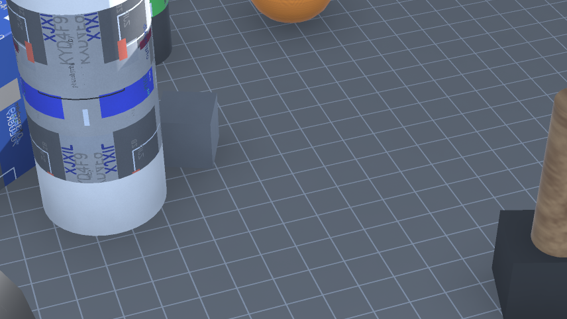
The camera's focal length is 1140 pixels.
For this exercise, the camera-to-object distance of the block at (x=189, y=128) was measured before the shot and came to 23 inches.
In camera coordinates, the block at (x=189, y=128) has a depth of 23 inches.
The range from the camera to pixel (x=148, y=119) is 21.1 inches.
